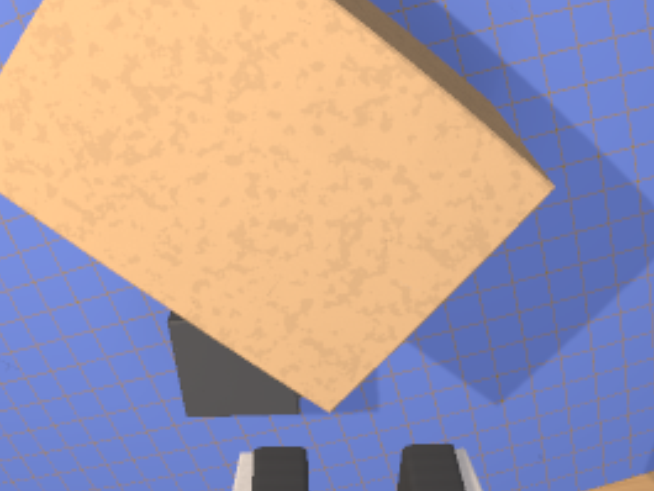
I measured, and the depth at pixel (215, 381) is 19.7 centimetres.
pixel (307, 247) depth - 14.4 centimetres
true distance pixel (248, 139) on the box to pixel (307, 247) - 2.4 centimetres
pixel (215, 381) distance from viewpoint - 19.7 centimetres
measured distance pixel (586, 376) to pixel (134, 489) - 16.6 centimetres
